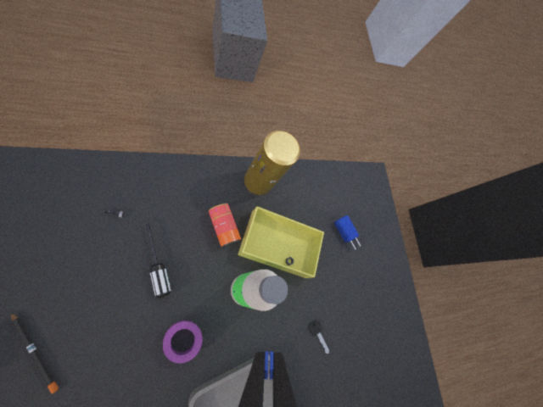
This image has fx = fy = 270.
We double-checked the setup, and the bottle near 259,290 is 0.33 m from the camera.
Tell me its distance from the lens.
0.33 m
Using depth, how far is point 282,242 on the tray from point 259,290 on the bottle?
0.19 m
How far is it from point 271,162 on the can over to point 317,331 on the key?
0.32 m
